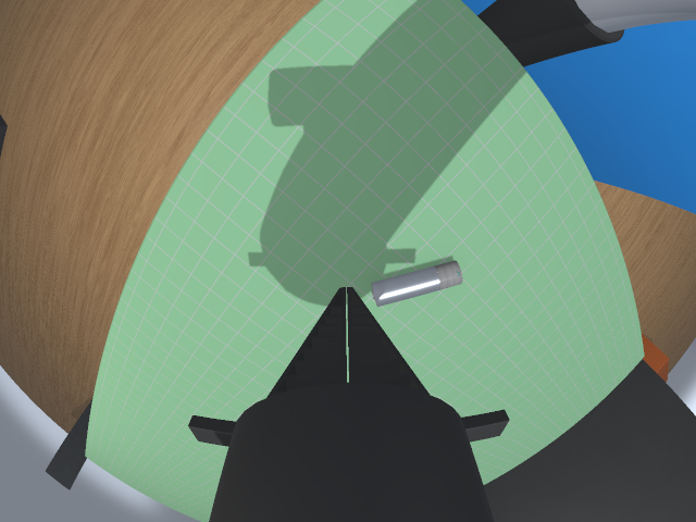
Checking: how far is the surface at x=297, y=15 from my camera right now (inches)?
32.7

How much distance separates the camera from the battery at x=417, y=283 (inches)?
7.9

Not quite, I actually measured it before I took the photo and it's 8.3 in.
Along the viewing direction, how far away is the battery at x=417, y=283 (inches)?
8.3

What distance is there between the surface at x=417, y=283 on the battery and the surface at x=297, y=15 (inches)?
48.6

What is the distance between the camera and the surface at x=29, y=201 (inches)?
42.2

